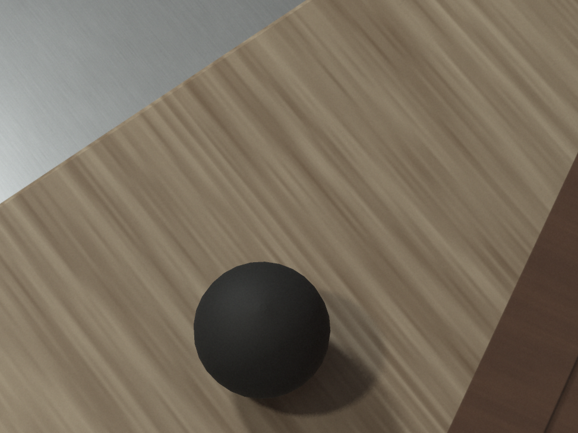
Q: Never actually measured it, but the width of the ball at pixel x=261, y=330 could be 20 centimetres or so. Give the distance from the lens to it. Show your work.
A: Actual span: about 4.2 cm
Endpoints: (213, 378), (310, 282)
Span in the image = sqrt((310 - 213)^2 + (378 - 282)^2) = 136 px
Focal length: about 2060 px
Distance from the camera = focal length * actual span / span in the image = 2060 * 4.2 / 136 = 63.6 cm
